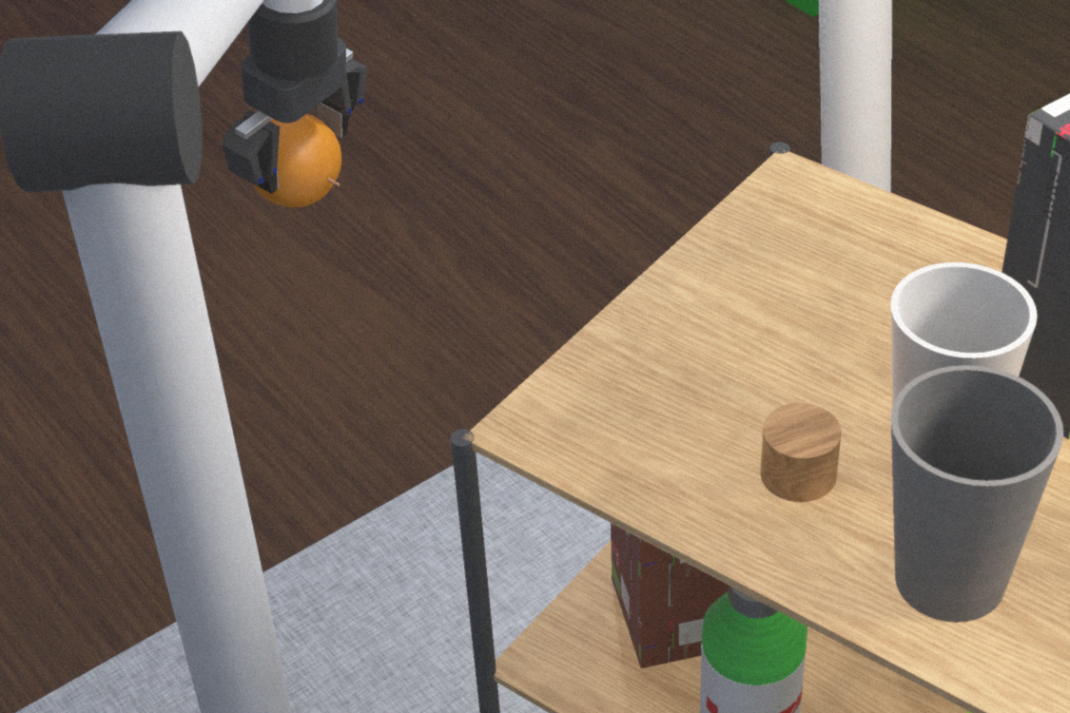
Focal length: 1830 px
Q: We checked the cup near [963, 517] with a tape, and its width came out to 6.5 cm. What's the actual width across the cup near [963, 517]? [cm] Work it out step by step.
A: Real size ≈ 6.5 cm (as stated)
There's nothing to calculate: the width is 6.5 cm.
